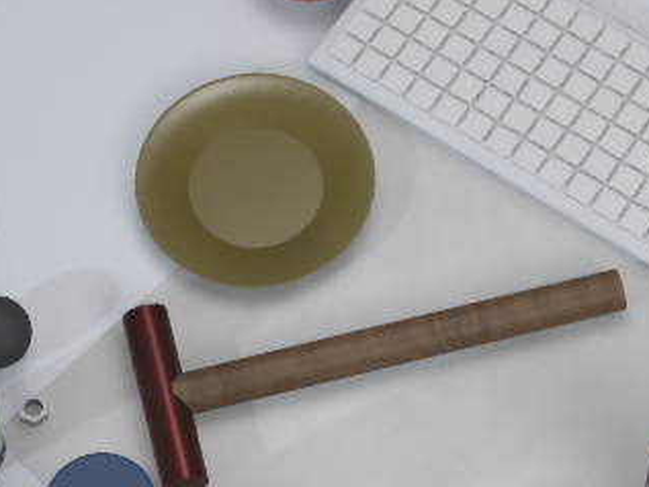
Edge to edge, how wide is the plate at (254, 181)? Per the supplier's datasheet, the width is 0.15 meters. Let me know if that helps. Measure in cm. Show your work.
Actual size = 15.0 cm (as stated)
Answer: 15.0 cm
